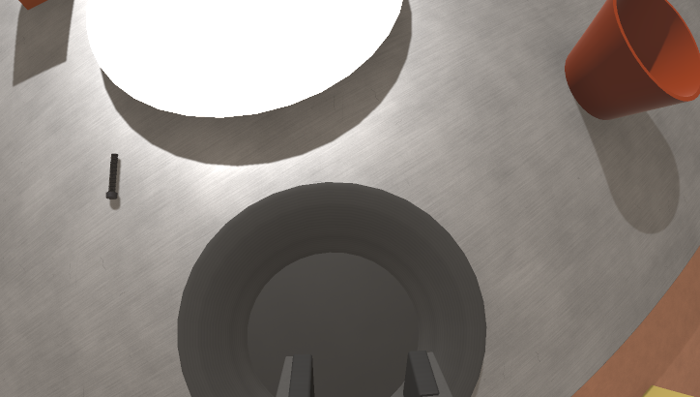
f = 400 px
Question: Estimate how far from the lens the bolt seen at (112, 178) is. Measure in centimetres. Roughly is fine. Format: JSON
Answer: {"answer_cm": 22}

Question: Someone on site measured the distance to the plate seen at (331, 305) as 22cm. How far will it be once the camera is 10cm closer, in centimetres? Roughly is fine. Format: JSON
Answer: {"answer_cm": 12}

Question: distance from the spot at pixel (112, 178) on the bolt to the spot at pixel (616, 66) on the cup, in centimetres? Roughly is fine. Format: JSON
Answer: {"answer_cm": 32}

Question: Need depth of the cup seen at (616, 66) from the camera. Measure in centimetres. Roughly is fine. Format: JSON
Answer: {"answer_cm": 20}

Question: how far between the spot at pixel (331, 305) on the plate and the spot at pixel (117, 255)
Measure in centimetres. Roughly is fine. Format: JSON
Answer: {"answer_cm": 13}

